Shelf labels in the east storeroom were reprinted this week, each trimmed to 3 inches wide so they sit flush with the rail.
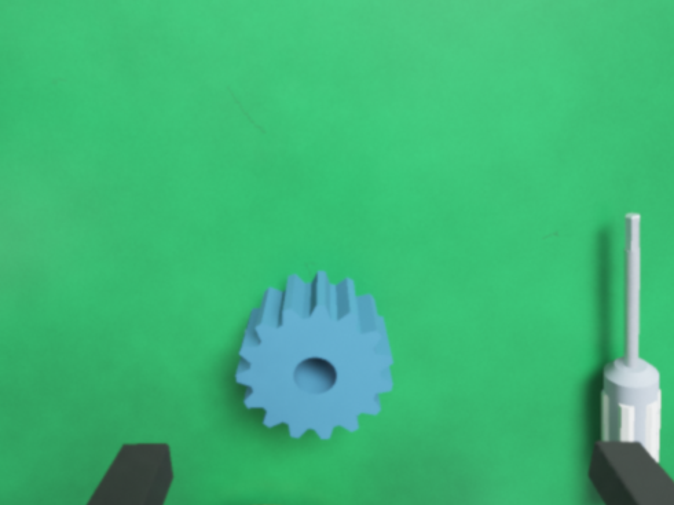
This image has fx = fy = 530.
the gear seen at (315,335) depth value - 5 inches
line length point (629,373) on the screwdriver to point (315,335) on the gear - 4 inches
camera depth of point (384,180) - 6 inches
